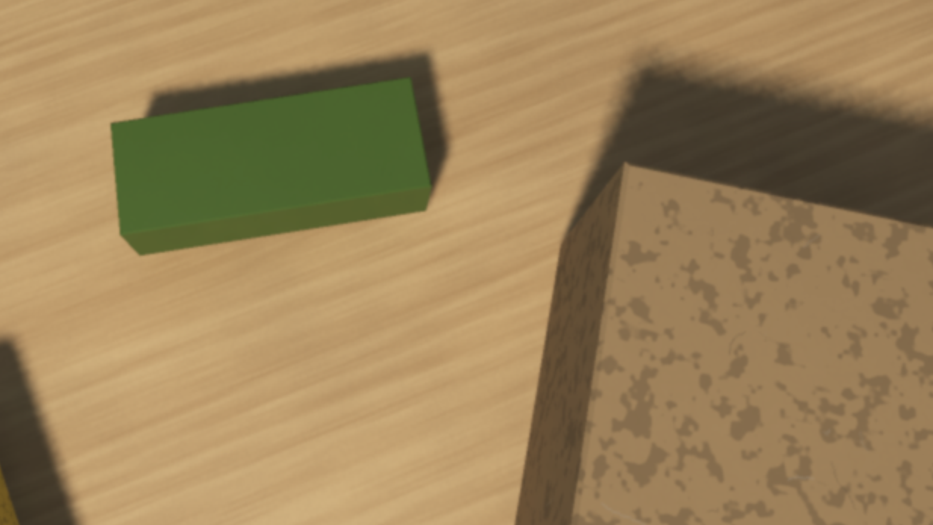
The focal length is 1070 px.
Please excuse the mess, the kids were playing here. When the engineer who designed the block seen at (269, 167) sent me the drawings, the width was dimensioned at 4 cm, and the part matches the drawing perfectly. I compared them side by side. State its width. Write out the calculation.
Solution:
Physical size ≈ 4.0 cm (from the question)
Answer: 4.0 cm
